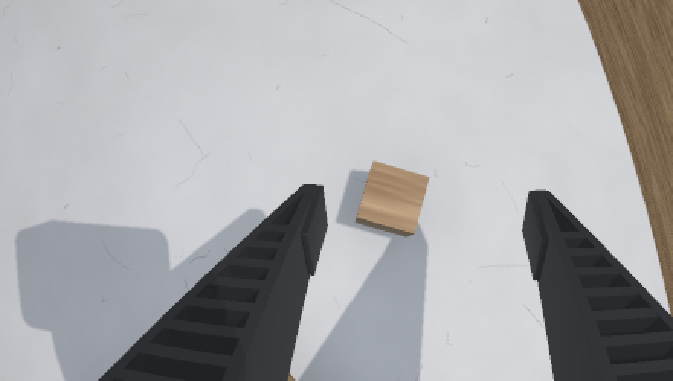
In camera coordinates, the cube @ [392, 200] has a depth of 21 centimetres.
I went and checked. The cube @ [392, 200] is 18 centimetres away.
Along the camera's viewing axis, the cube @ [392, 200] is 18 centimetres out.
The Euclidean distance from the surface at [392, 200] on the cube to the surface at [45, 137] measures 16.7 centimetres.
